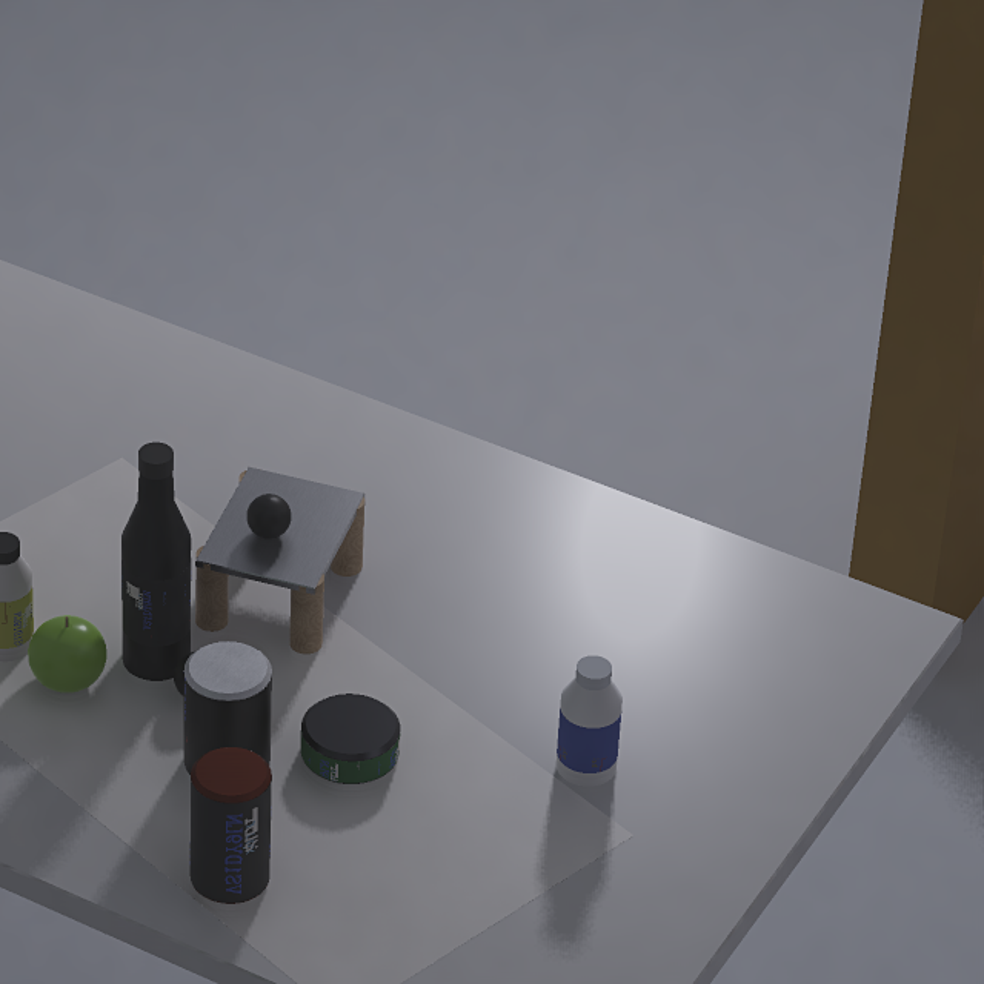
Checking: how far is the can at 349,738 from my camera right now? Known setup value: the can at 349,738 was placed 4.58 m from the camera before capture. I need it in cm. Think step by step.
Depth = 458.0 cm (from the question)
So the depth is 458.0 cm.
